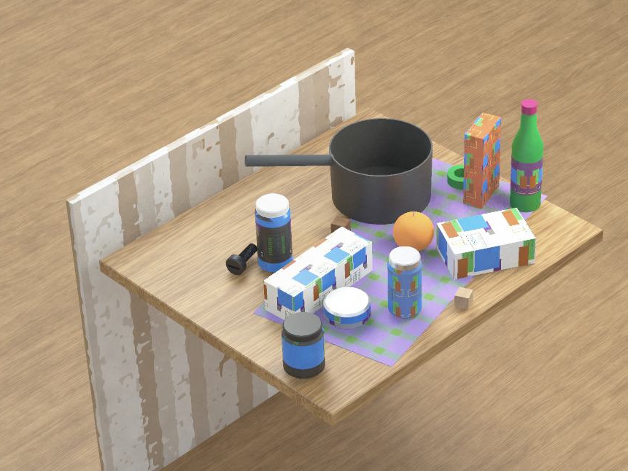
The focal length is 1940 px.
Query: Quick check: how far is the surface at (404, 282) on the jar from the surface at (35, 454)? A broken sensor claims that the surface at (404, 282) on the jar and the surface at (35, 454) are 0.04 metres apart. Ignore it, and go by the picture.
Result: Straight line: 1.15 metres.
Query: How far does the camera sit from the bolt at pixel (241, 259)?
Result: 3.6 metres from the camera.
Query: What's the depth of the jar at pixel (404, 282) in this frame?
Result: About 3.44 metres from the camera.
